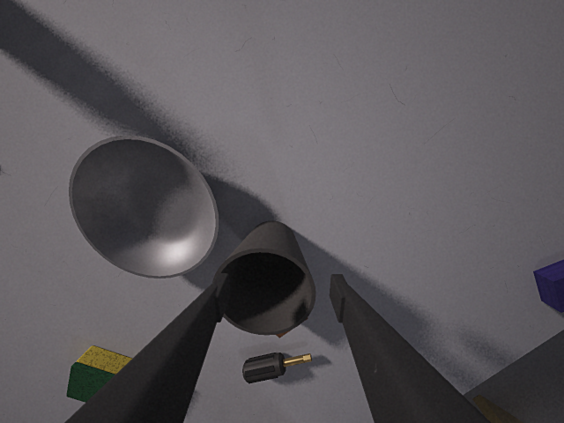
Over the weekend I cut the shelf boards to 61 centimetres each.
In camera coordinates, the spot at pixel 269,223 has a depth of 20 centimetres.
